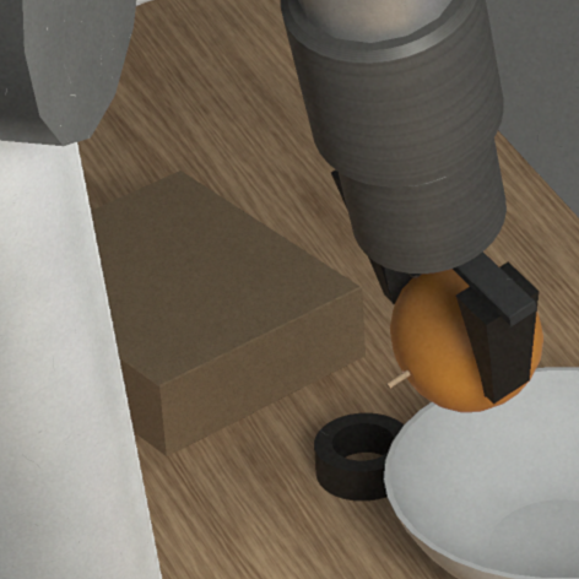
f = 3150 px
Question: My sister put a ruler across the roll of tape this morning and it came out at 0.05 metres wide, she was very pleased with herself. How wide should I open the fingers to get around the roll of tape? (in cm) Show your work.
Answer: Actual size = 5.0 cm, as given
No estimate is needed, so the answer is 5.0 cm.
